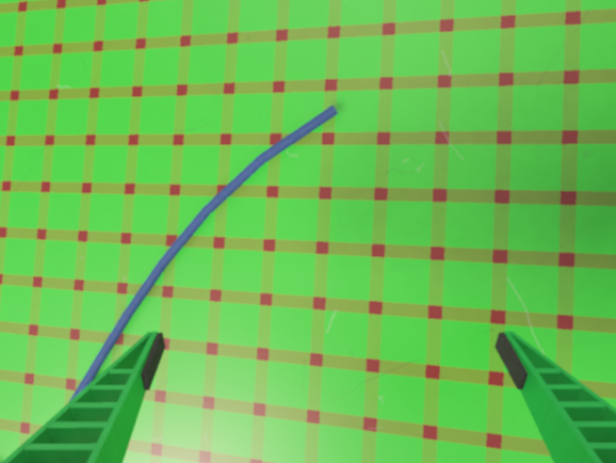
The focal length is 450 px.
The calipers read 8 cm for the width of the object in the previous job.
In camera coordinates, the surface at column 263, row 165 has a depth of 21 cm.
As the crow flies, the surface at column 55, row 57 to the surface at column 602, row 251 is 27 cm.
